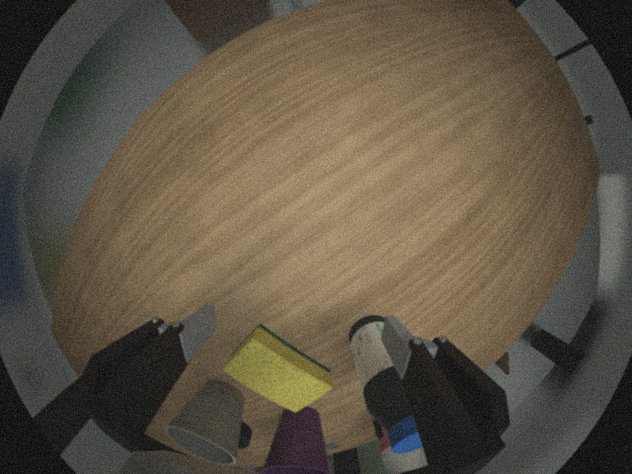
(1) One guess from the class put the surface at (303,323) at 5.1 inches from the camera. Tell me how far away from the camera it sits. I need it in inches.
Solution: The camera depth at the surface at (303,323) is 7.7 inches.
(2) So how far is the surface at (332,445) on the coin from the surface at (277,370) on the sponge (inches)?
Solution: Taking depth into account, the surface at (332,445) on the coin and the surface at (277,370) on the sponge are 9.4 inches apart.
